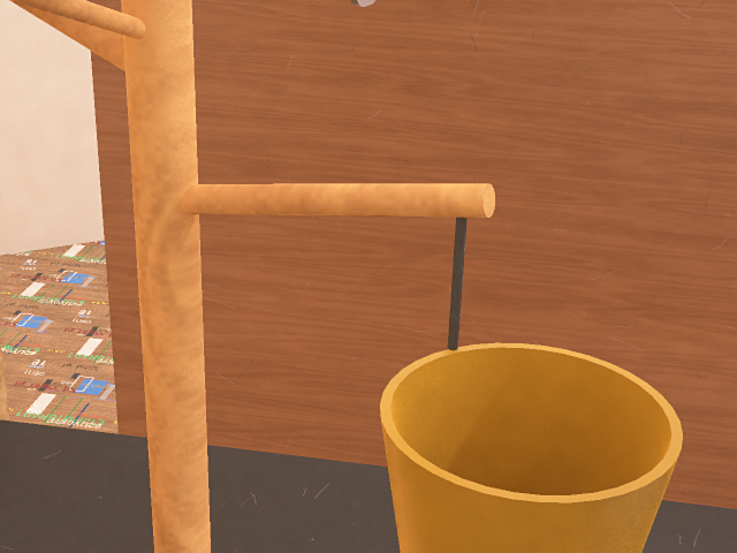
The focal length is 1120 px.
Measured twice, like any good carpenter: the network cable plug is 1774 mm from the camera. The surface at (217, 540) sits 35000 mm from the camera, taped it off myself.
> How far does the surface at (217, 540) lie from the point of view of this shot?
Roughly 573 mm. The 35000 mm figure must have the wrong number or unit.
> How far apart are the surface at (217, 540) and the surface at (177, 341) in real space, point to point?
221 mm
